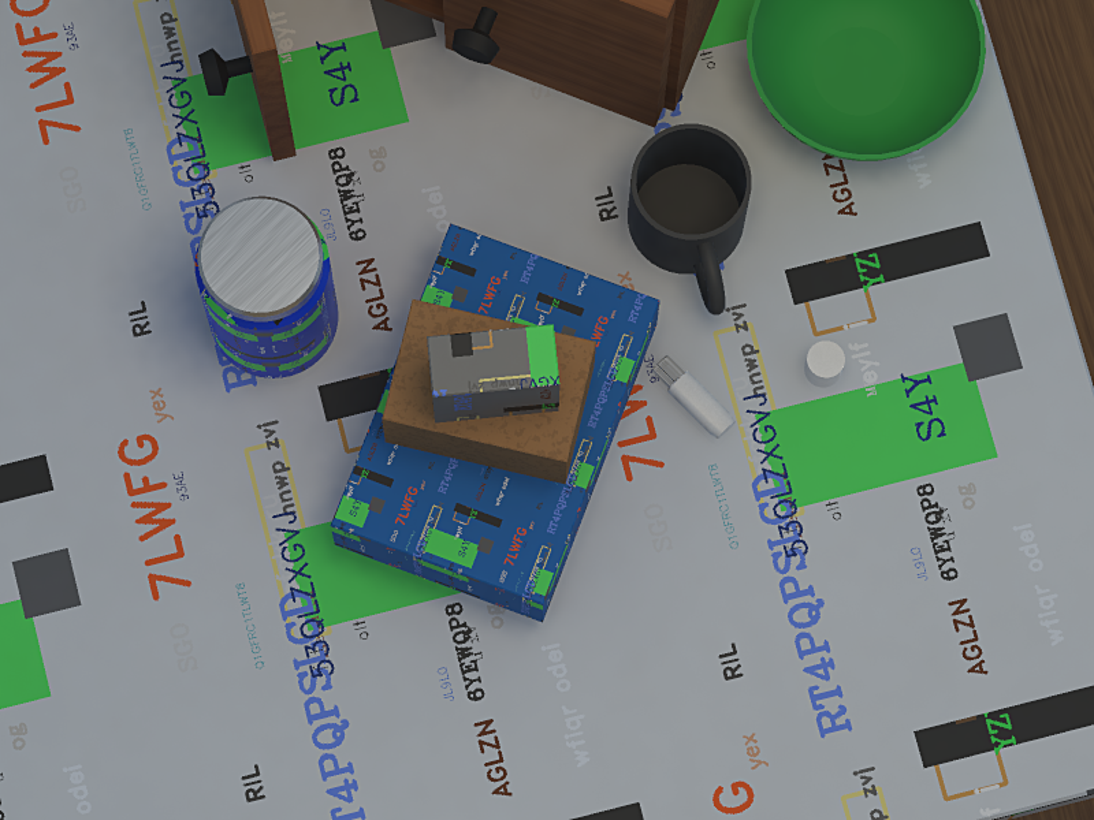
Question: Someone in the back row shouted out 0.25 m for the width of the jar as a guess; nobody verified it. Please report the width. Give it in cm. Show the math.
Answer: Distance ~ 233.1 cm
Edges: (203, 303), (331, 271)
Size in pixels = sqrt((331 - 203)**2 + (303 - 271)**2) = 132 px
Focal length ~ 4180 px
Real size = distance * size in pixels / focal length = 233.1 * 132 / 4180 = 7.4 cm
